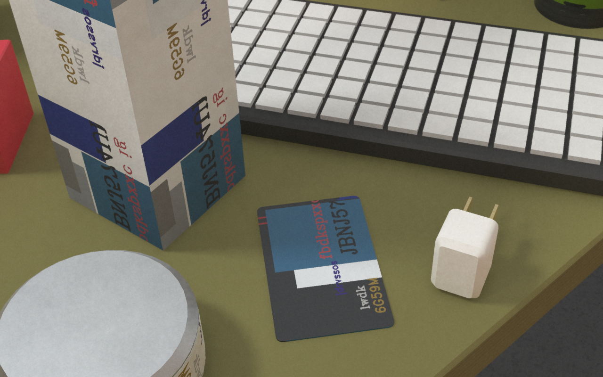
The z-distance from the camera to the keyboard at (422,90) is 47.8 centimeters.
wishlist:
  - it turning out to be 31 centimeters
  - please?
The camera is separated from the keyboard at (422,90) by 47.8 centimeters.
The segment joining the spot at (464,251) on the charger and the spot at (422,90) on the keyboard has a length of 14 centimeters.
